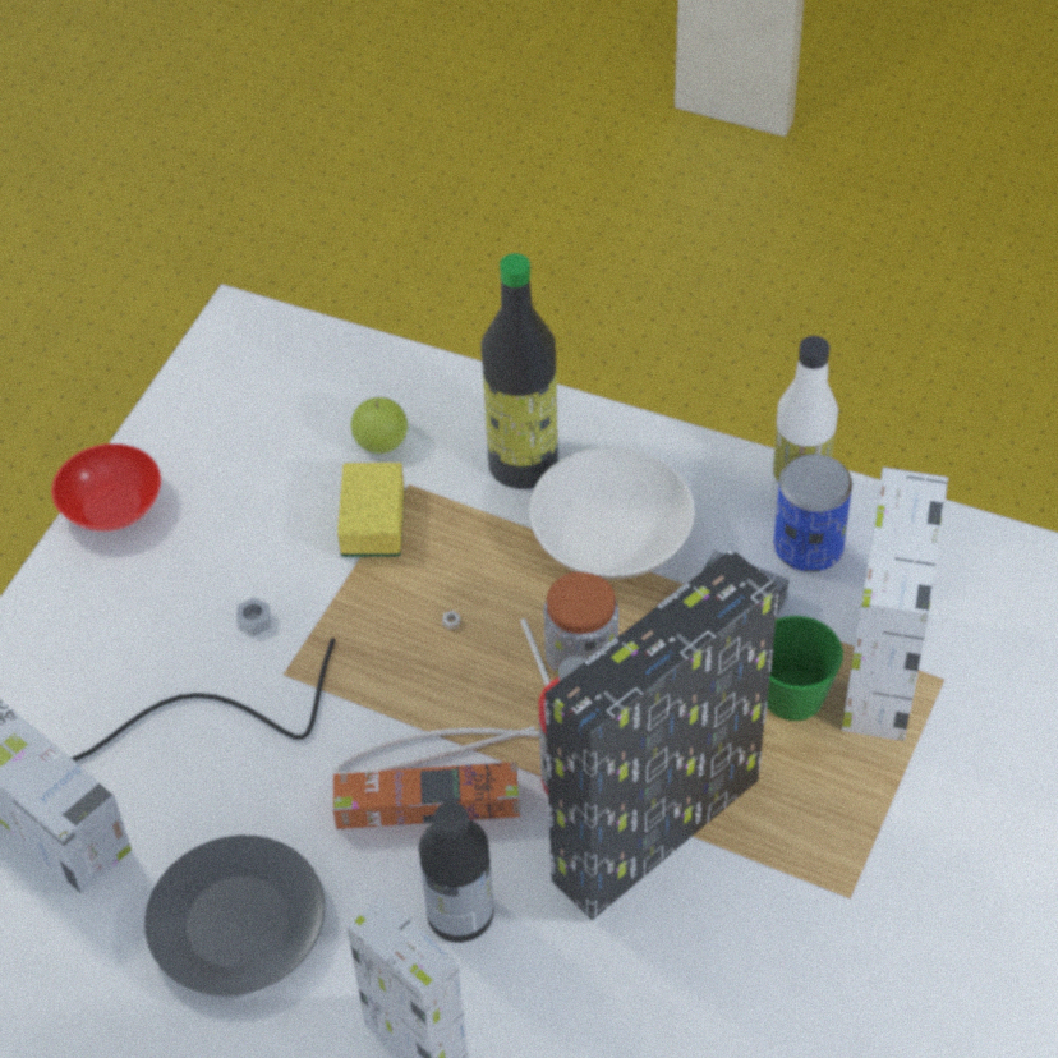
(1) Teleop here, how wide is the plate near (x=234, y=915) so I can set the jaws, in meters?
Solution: 0.16 m
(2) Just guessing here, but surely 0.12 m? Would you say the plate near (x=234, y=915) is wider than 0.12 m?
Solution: yes
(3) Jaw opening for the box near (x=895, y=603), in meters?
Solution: 0.06 m
